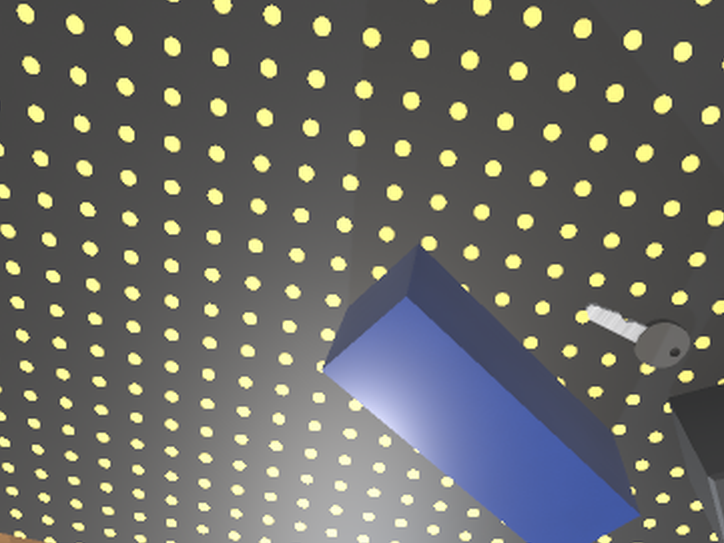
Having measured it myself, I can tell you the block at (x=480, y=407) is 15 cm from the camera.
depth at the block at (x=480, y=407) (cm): 15
